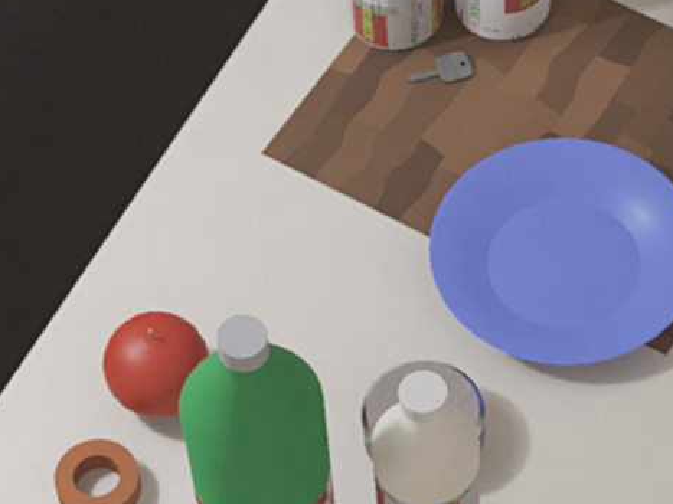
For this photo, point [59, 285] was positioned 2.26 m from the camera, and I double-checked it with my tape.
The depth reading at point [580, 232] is 1.73 m.
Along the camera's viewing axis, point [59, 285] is 2.26 m out.
